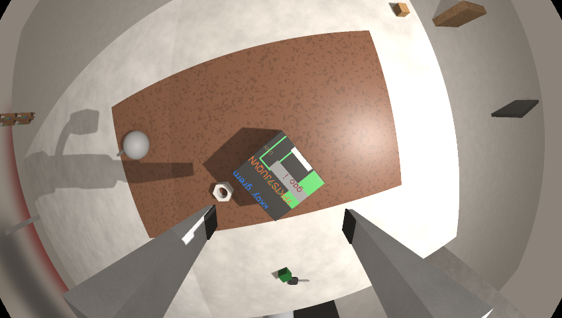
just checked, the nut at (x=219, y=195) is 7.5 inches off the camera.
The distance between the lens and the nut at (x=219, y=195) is 7.5 inches.
